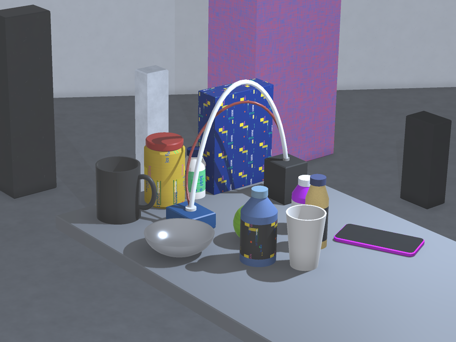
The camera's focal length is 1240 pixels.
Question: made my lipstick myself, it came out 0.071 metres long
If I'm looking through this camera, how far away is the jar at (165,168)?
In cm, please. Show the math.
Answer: Real size ≈ 15.2 cm
Edges: (164, 132), (164, 208)
Size in pixels = 208 − 132 = 76 px
Distance = focal length × real size ÷ size in pixels = 1240 × 15.2 ÷ 76 = 248.0 cm
